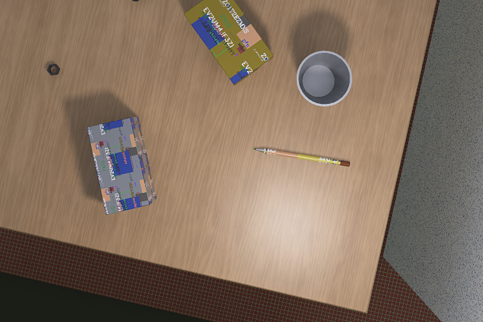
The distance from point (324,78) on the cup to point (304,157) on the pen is 122 mm.
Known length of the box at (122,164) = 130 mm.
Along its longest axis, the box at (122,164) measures 130 mm.
